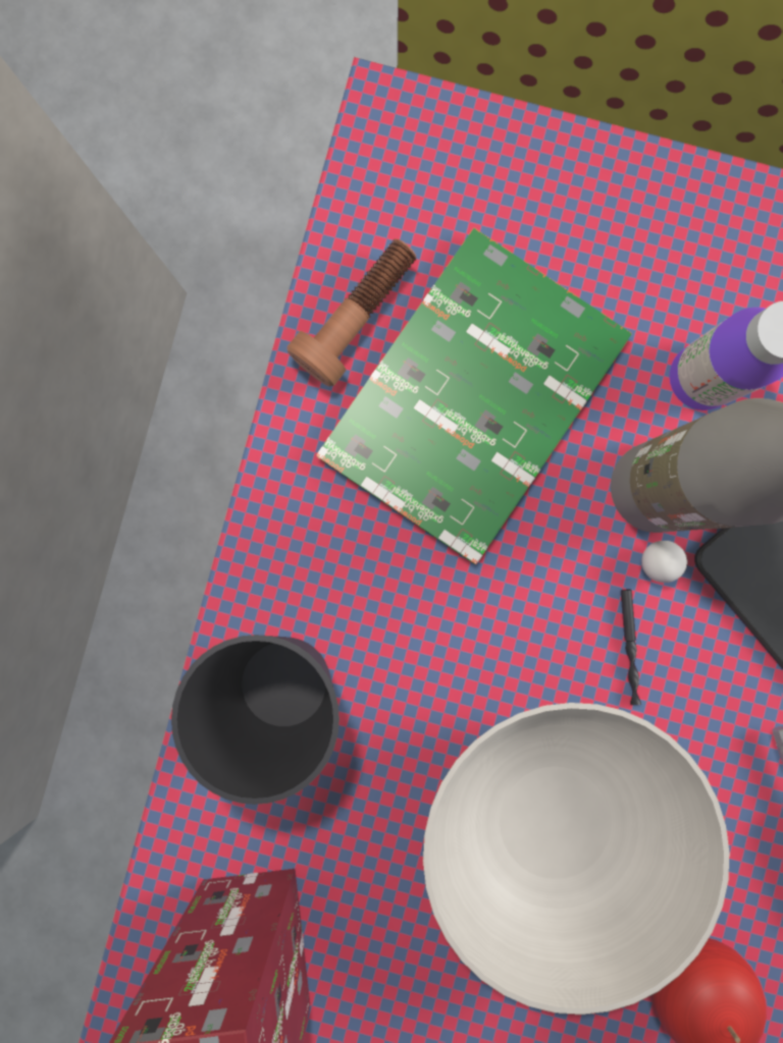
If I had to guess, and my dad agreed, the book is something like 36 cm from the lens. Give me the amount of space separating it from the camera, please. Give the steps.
Real size ≈ 12.3 cm
Edges: (395, 341), (553, 449)
Apparent size = √((553 − 395)² + (449 − 341)²) = 191 px
Focal length ≈ 750 px
Distance = focal length × real size ÷ apparent size = 750 × 12.3 ÷ 191 = 48.3 cm
